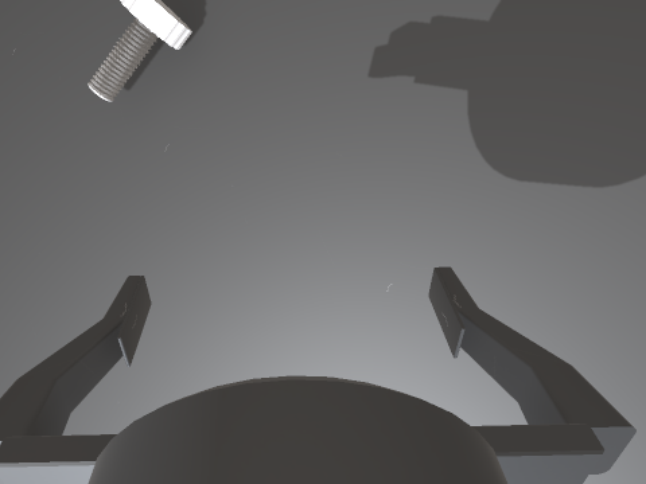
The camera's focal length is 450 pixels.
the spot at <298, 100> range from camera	29 cm
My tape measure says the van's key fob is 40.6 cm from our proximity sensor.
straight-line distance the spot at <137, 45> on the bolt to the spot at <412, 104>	18.6 cm
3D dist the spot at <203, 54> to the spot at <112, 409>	27 cm
